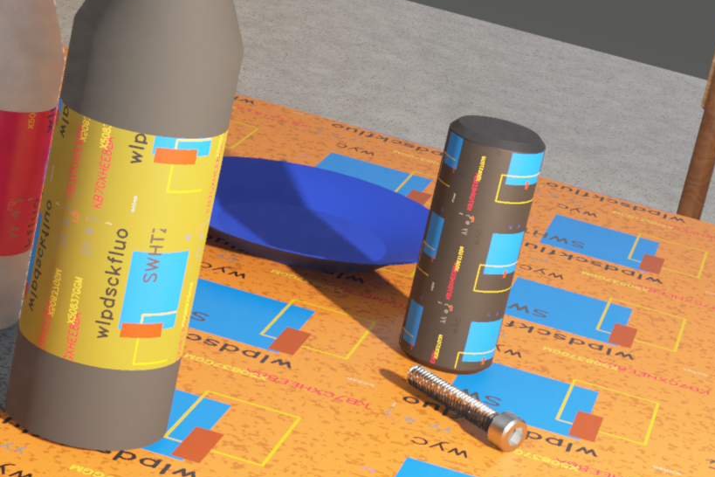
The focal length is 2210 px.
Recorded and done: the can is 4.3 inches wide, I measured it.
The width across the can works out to 4.3 inches.
